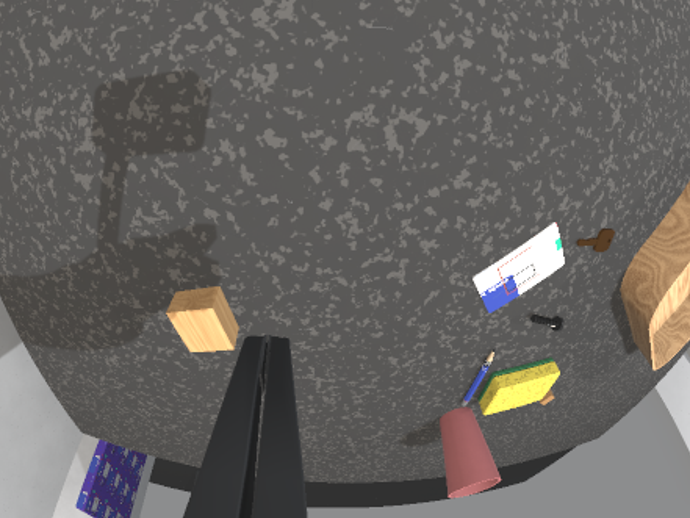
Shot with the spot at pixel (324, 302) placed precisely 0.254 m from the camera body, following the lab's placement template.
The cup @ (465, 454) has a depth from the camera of 0.327 m.
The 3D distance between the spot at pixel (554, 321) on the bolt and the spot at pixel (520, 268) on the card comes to 0.096 m.
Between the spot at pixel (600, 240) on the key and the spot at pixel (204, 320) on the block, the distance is 0.348 m.
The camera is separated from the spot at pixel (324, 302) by 0.254 m.
